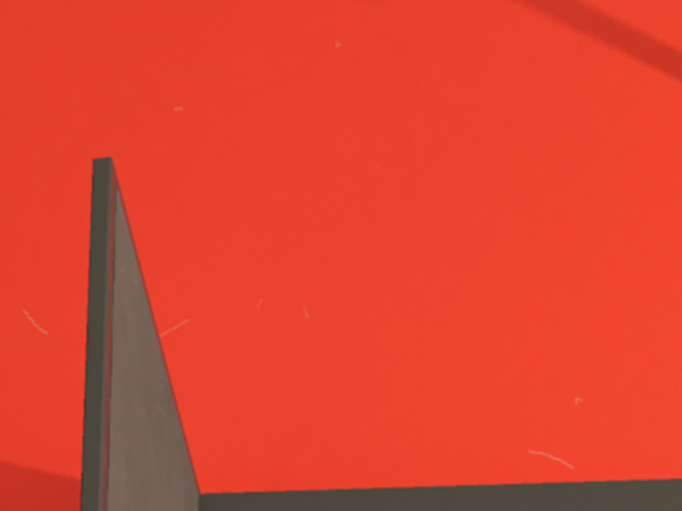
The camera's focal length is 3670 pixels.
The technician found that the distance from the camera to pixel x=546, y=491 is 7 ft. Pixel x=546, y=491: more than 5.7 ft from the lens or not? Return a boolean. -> true
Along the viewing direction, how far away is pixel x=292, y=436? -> about 7.2 ft
